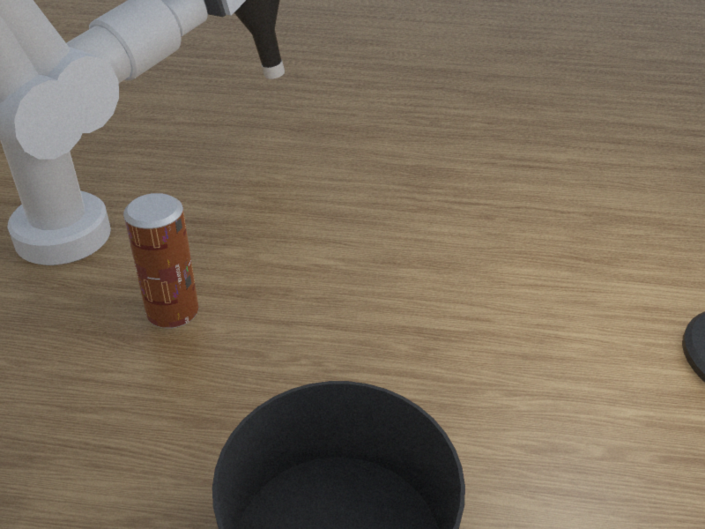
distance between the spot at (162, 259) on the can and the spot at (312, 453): 225 mm
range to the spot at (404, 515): 555 mm
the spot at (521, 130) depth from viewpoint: 1044 mm
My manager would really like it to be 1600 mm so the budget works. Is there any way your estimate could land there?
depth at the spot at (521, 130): 1044 mm
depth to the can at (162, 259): 652 mm
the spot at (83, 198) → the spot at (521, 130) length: 619 mm
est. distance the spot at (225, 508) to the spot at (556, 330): 389 mm
